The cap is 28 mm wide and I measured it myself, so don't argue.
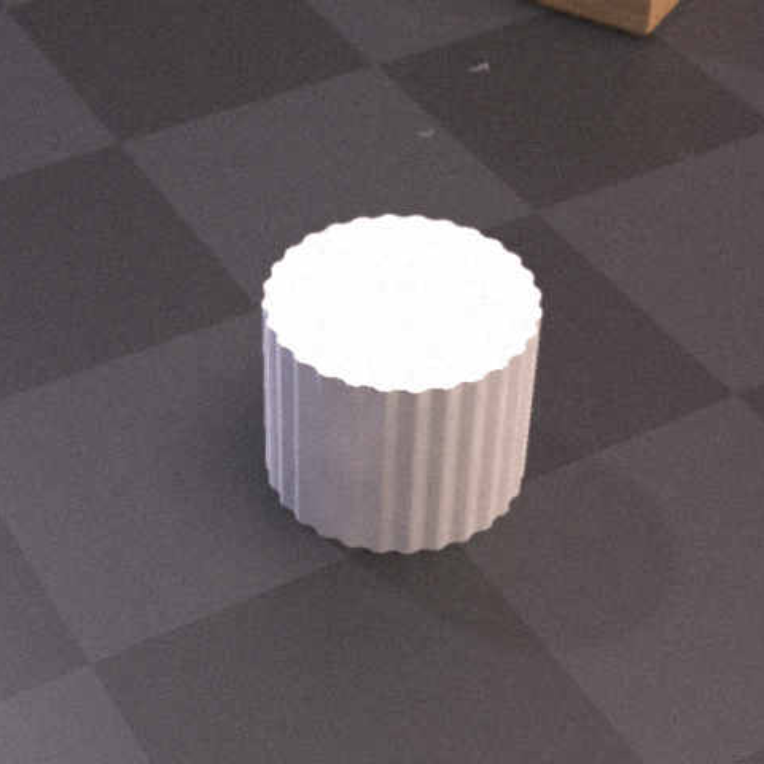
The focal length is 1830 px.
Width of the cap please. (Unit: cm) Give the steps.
Physical size ≈ 2.8 cm (given)
So the width is 2.8 cm.
